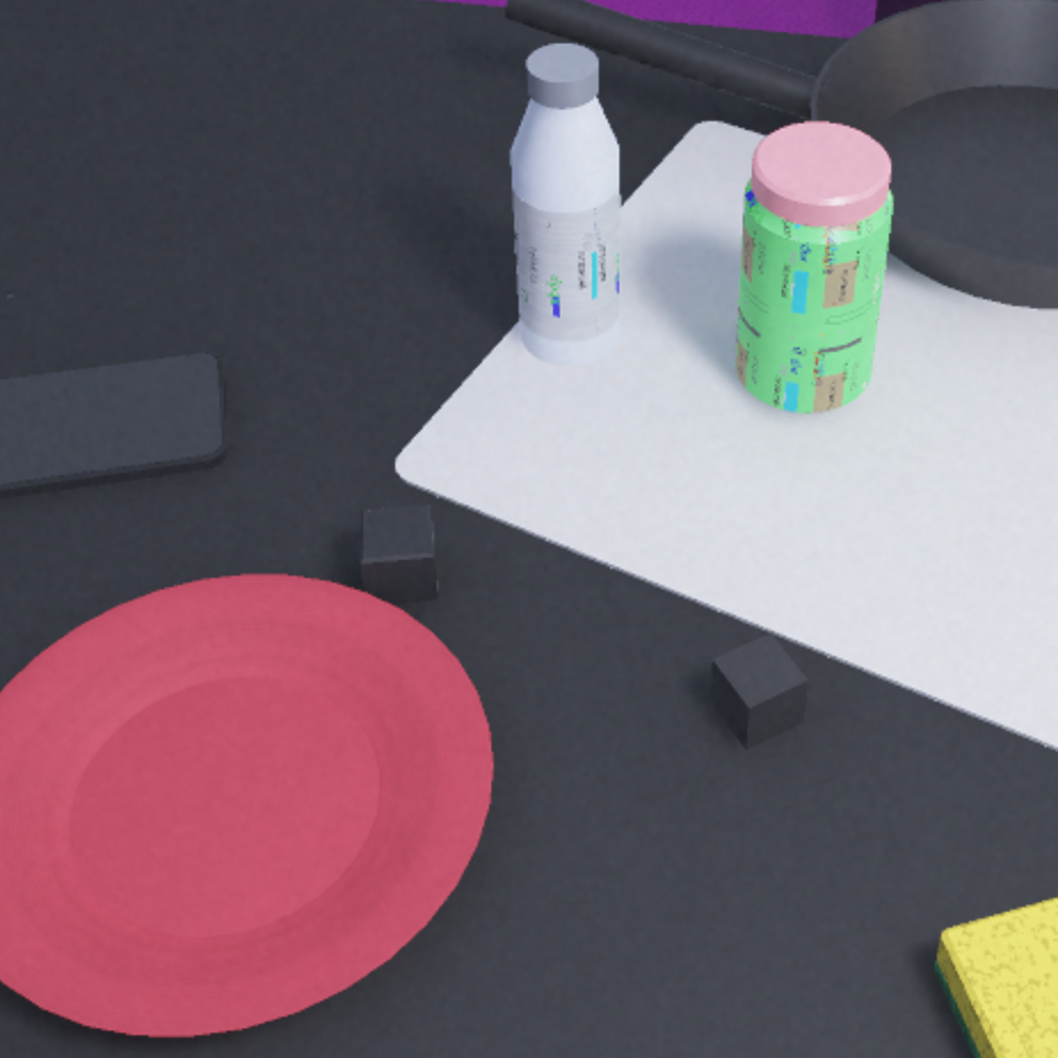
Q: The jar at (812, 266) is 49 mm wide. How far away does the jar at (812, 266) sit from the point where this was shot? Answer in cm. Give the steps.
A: Actual span = 4.9 cm (as stated)
Edge pixels: (741, 259), (882, 276)
Apparent span = sqrt((882 - 741)^2 + (276 - 259)^2) = 142 px
Focal length: about 1800 px
Depth = focal length * actual span / apparent span = 1800 * 4.9 / 142 = 62.1 cm
